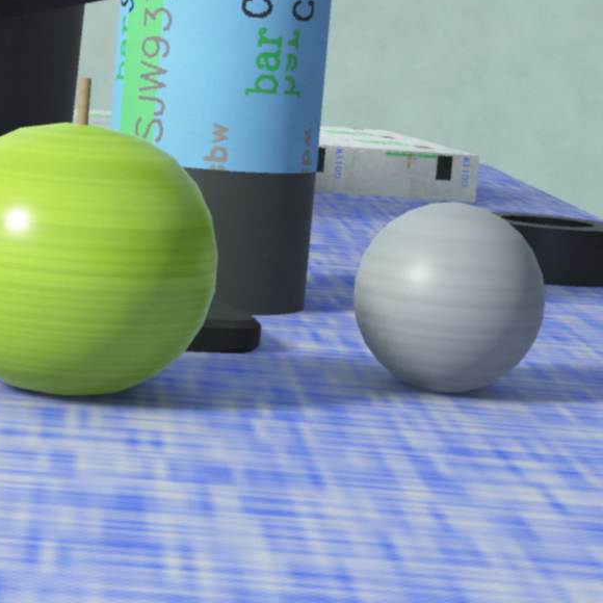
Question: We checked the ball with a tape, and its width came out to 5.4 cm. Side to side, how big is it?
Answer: 5.4 cm

